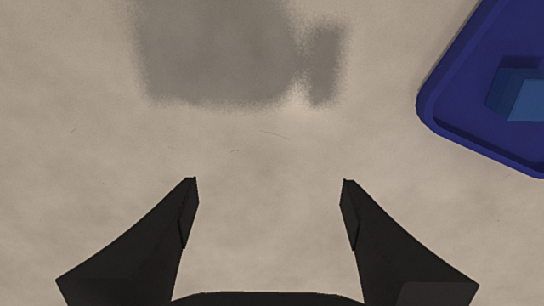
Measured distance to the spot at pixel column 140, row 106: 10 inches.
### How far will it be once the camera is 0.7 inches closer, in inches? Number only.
9.3

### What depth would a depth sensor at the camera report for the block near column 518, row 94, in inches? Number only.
8.5

